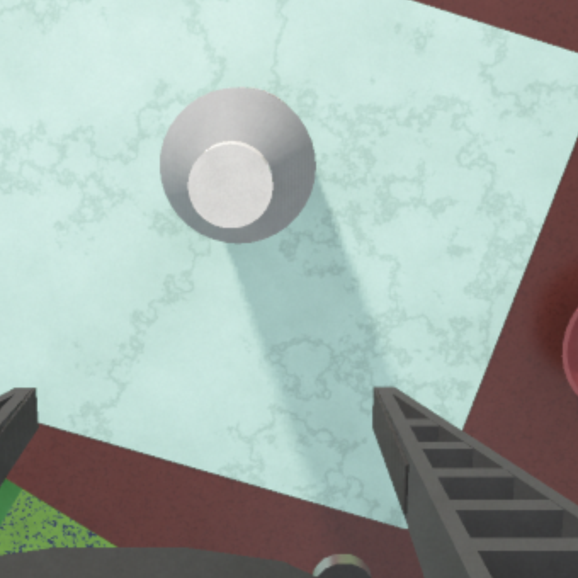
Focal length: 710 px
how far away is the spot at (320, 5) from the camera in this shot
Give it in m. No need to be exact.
0.42 metres

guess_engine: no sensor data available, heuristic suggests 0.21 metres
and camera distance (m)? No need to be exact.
0.42 metres

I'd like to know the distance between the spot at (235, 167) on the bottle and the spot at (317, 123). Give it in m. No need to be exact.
0.21 metres

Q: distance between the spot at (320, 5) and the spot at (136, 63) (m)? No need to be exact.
0.12 metres

